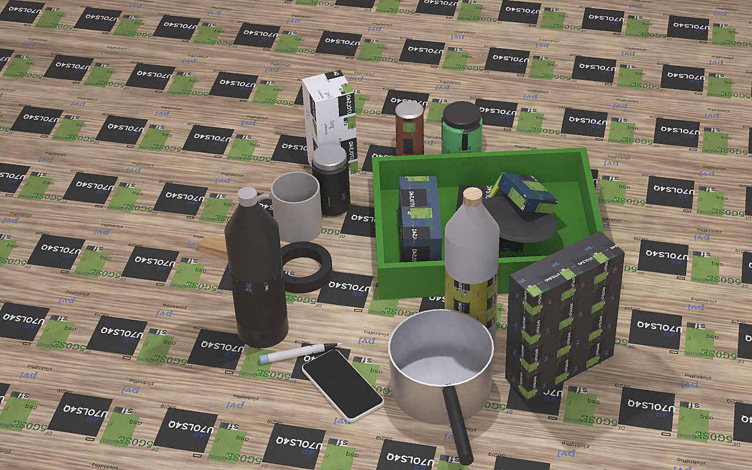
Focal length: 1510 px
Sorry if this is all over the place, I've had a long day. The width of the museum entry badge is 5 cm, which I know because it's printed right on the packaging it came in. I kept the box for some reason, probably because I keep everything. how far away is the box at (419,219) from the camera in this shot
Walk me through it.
True span: about 7.2 cm
Endpoints: (398, 219), (439, 217)
Span in the image = sqrt((439 - 398)^2 + (219 - 217)^2) = 41 px
Depth = focal length * true span / span in the image = 1510 * 7.2 / 41 = 265.2 cm
